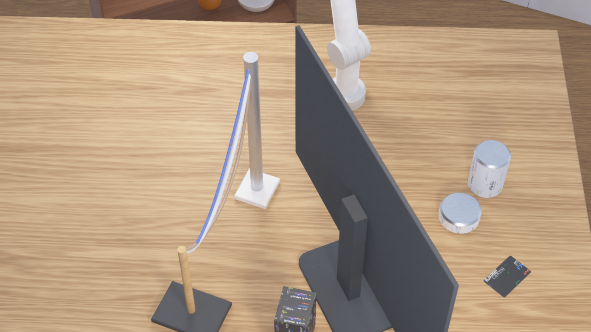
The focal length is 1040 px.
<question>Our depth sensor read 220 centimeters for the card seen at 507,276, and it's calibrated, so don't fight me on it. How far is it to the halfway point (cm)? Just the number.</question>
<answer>110</answer>
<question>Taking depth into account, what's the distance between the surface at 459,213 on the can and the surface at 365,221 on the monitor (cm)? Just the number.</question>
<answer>39</answer>
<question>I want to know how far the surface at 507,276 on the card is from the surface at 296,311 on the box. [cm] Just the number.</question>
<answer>49</answer>
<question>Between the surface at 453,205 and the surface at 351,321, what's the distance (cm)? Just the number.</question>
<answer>36</answer>
